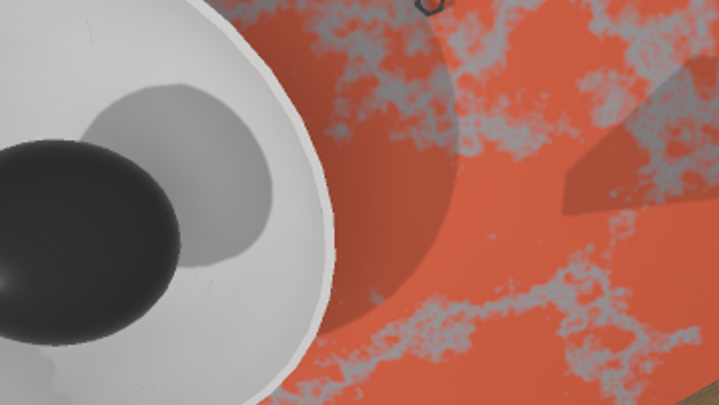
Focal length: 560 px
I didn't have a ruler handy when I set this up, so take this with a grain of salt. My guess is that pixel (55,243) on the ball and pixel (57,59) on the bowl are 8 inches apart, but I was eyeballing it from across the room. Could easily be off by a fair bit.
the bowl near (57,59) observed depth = 9 inches.
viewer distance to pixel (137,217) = 7 inches.
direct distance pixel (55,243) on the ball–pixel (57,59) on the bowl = 3 inches.
